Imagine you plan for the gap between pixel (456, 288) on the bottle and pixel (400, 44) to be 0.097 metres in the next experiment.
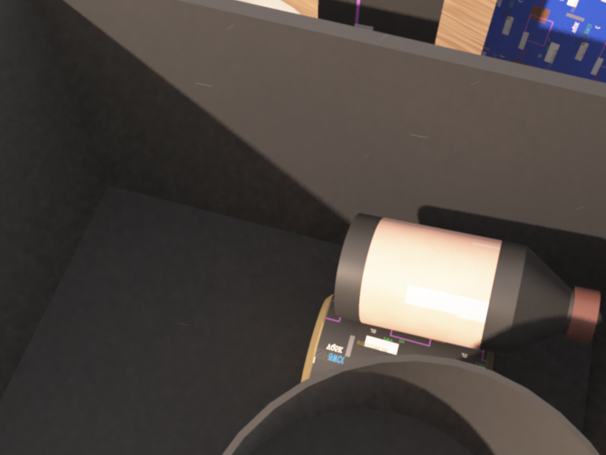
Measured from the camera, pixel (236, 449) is 0.307 metres away.
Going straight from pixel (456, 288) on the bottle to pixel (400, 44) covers 0.132 metres.
